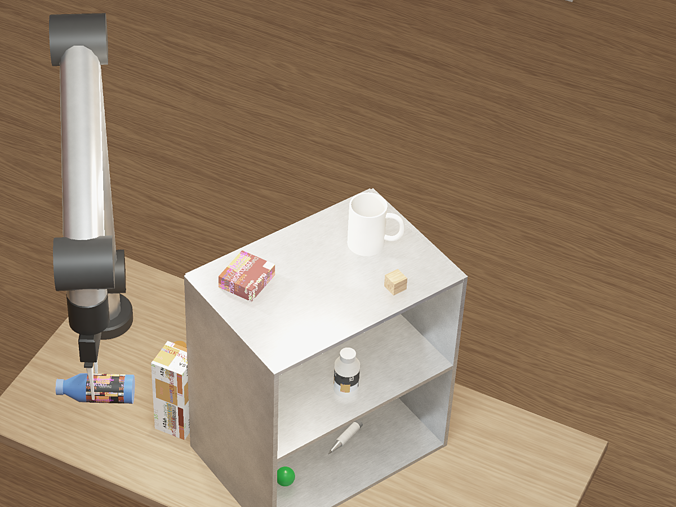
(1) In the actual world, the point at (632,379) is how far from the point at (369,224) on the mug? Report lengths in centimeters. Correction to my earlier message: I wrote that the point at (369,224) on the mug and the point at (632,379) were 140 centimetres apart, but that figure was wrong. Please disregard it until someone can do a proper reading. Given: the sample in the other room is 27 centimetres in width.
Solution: 165 centimetres.
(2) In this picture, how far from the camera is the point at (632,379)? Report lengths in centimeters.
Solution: 464 centimetres.
